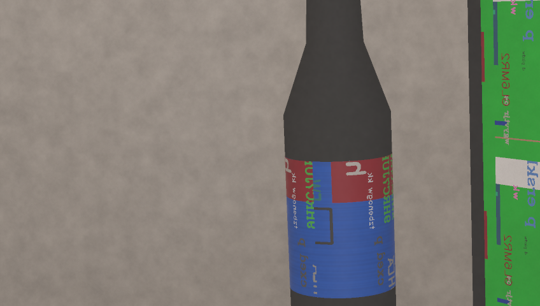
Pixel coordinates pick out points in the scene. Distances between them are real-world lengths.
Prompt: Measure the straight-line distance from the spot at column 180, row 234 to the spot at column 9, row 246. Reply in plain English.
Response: As the crow flies, the spot at column 180, row 234 to the spot at column 9, row 246 is 47.7 centimetres.

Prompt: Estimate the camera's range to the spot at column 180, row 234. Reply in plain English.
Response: Seen from the camera, the spot at column 180, row 234 lies at a depth of 302.4 centimetres.

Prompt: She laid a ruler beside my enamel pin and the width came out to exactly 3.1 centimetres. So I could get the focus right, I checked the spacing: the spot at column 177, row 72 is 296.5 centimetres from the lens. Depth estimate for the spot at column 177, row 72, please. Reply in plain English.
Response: The spot at column 177, row 72 has a depth from the camera of 296.5 centimetres.

